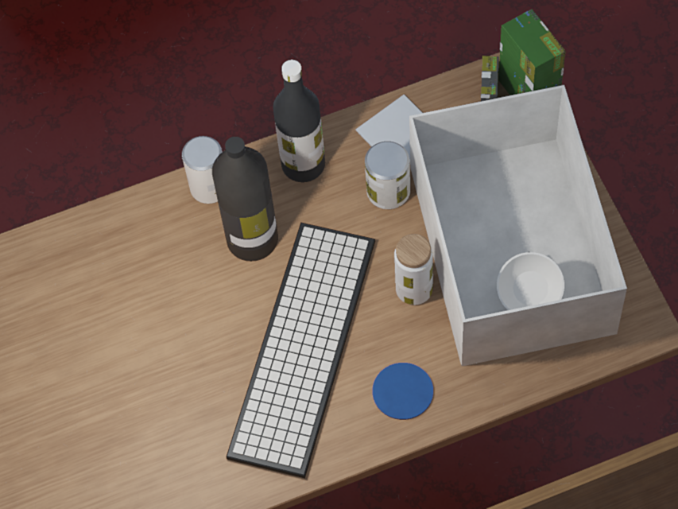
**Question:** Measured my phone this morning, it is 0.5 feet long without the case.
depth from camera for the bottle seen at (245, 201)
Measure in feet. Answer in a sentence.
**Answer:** That's 9.6 feet.

